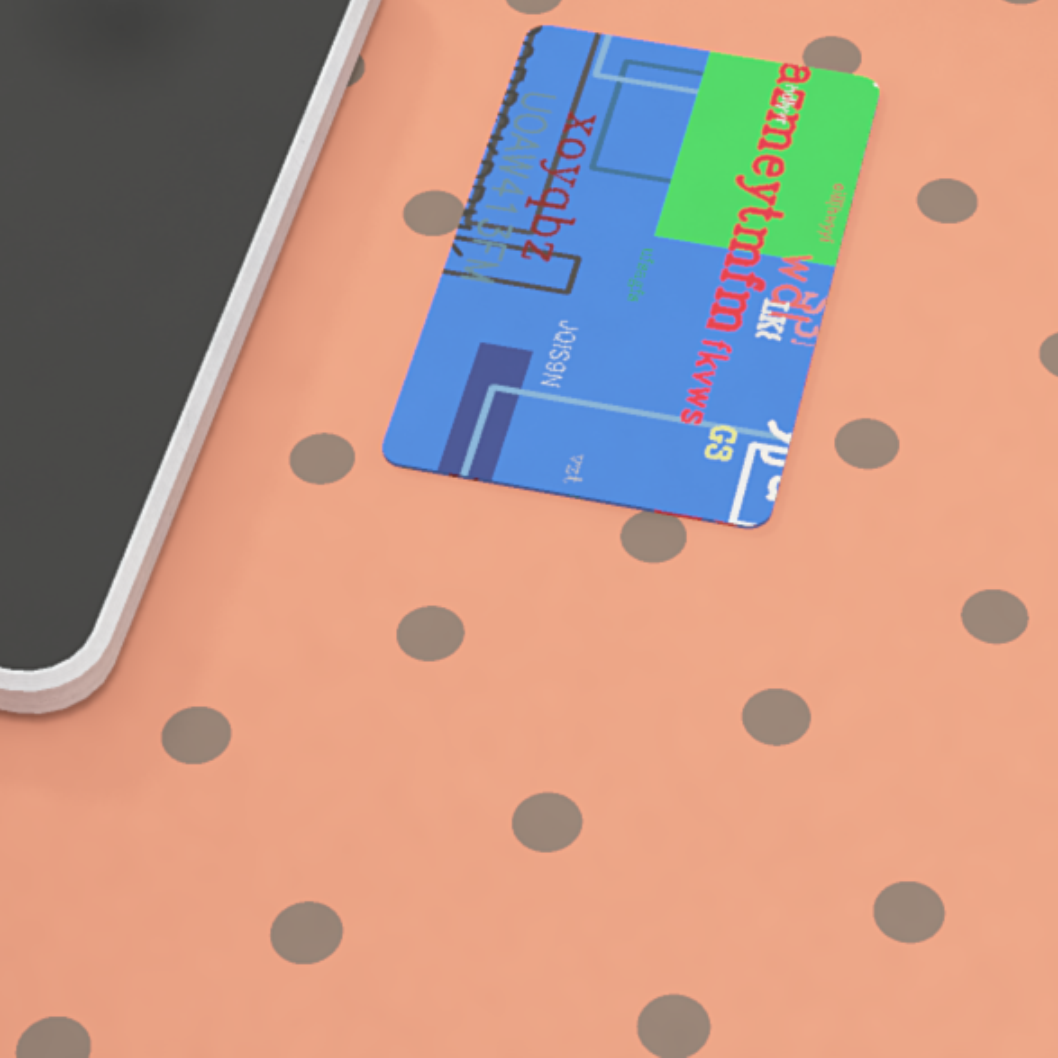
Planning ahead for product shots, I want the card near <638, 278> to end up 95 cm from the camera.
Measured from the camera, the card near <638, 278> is 49.1 cm away.
